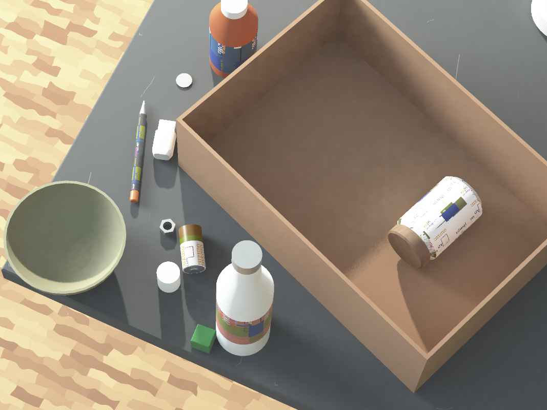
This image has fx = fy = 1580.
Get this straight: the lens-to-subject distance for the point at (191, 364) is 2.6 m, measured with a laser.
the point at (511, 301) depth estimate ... 1.7 m
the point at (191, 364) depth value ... 2.6 m
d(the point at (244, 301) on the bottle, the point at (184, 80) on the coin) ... 0.4 m
